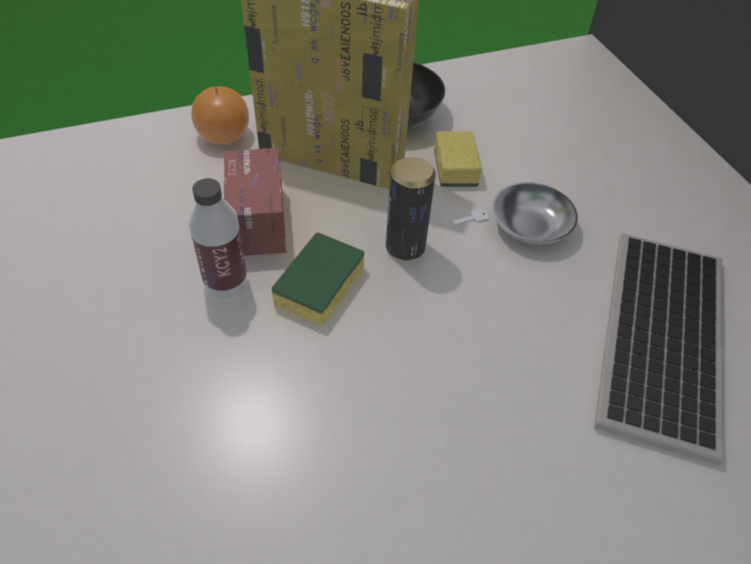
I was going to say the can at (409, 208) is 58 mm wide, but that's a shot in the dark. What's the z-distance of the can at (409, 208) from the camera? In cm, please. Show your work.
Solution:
Physical size ≈ 5.2 cm
Opposite edges: (388, 207), (431, 210)
Size in the image = √((431 − 388)² + (210 − 207)²) = 43 px
Focal length ≈ 670 px
Distance = focal length × physical size / size in the image = 670 × 5.2 / 43 = 81.0 cm
